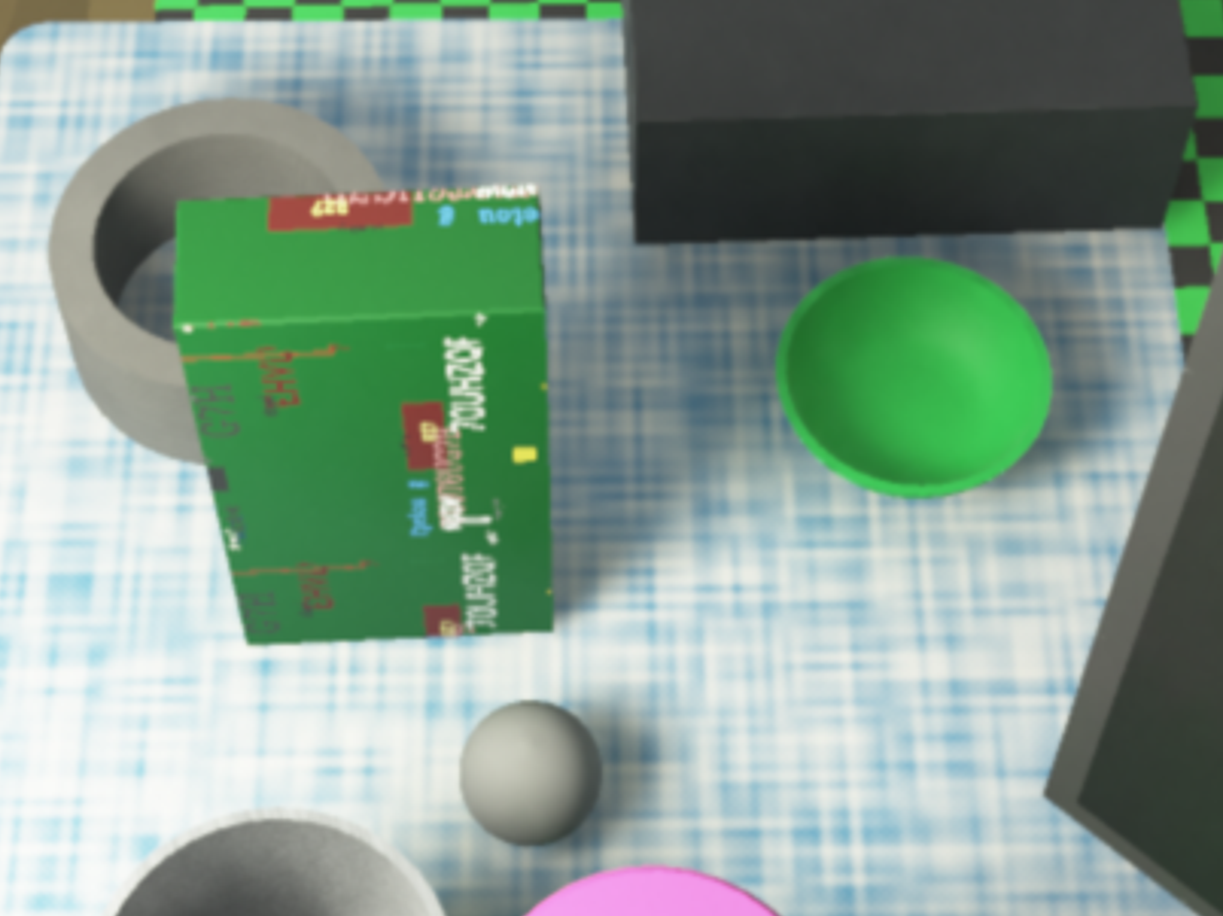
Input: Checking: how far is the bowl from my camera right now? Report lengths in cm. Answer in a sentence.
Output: Its depth is about 90.8 cm.
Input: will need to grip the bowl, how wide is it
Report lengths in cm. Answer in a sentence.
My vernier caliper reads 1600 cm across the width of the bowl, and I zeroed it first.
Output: I think there's been a mix-up: it looks like 7.9 cm, not 1600 cm.
